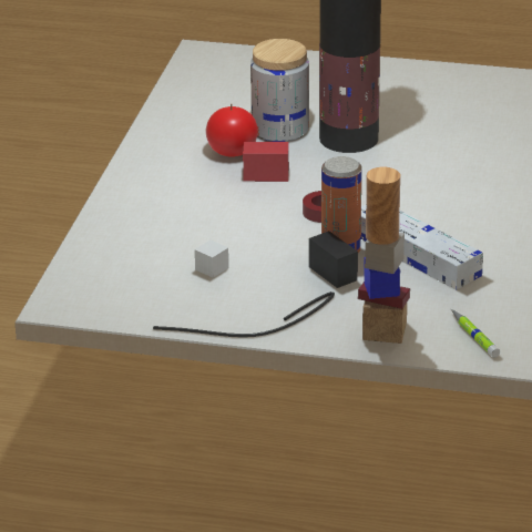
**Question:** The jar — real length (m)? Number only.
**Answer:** 0.15

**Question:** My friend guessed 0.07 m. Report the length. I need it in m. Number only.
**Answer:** 0.15

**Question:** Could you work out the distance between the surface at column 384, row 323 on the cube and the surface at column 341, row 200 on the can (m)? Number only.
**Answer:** 0.21

